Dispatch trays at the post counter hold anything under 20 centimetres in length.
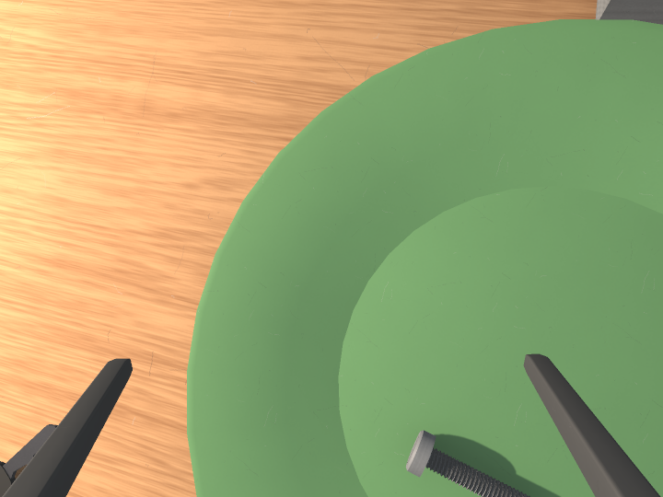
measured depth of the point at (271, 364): 19 centimetres
